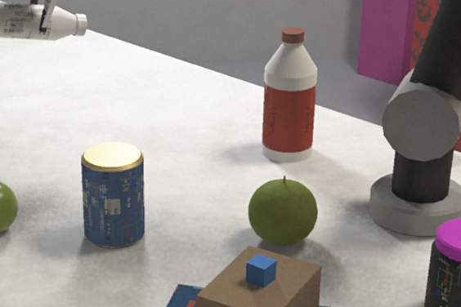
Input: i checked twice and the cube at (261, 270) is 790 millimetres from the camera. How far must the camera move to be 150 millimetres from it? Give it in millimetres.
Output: 640 millimetres.
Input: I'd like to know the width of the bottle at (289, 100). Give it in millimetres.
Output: 48 millimetres.
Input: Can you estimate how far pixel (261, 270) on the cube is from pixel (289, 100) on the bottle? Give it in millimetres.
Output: 316 millimetres.
